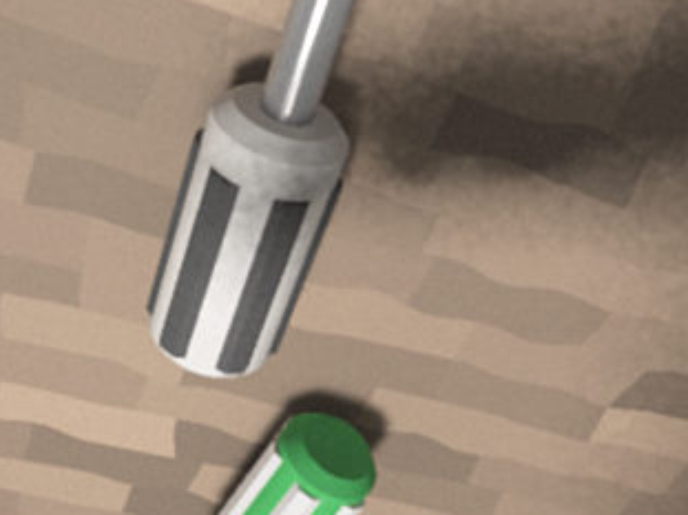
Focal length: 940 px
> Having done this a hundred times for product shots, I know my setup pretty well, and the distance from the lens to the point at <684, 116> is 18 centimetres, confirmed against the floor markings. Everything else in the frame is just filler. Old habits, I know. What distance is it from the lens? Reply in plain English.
That's 18 centimetres.
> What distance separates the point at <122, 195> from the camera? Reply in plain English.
The camera is 18.8 centimetres from the point at <122, 195>.
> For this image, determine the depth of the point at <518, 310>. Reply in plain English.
The depth is 20.7 centimetres.
